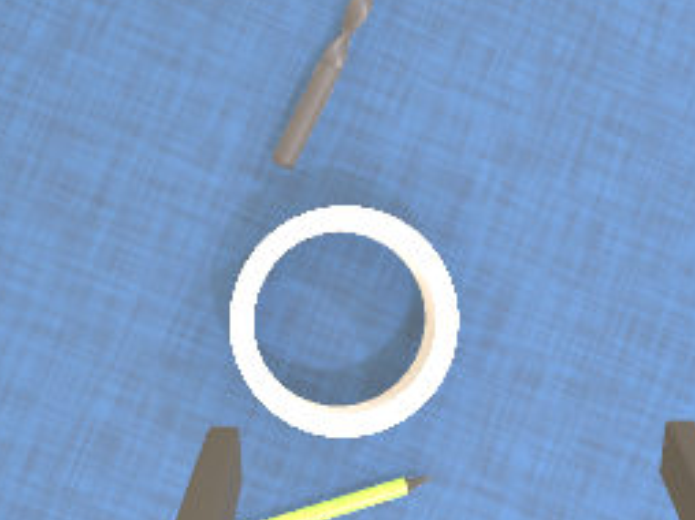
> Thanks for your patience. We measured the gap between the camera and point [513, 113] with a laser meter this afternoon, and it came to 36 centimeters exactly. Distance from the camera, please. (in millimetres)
360 millimeters
